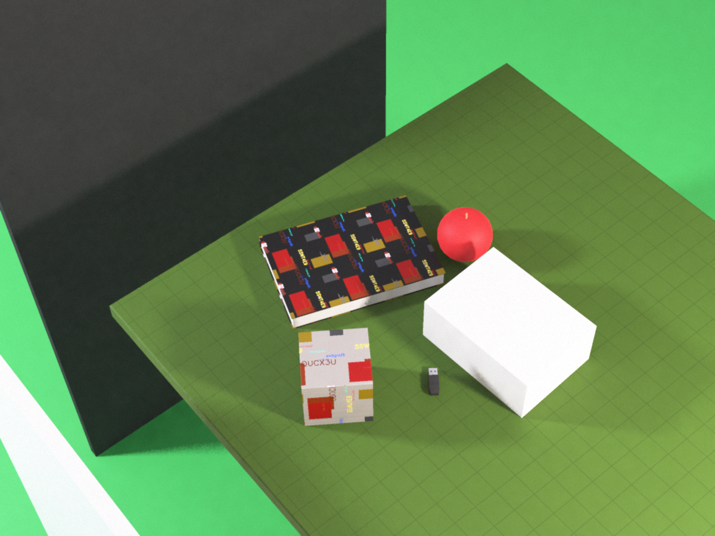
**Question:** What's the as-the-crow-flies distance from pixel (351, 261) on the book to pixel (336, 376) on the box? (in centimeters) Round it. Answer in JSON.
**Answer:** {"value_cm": 25}

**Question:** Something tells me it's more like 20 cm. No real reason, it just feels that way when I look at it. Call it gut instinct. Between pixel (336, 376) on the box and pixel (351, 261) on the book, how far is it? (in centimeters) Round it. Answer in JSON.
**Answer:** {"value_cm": 25}

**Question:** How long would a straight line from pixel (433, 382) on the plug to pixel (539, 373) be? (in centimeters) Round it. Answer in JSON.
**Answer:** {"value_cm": 16}

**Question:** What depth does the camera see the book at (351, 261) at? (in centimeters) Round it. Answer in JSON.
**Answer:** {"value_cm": 177}

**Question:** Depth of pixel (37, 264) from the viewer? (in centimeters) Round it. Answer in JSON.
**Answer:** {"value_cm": 211}

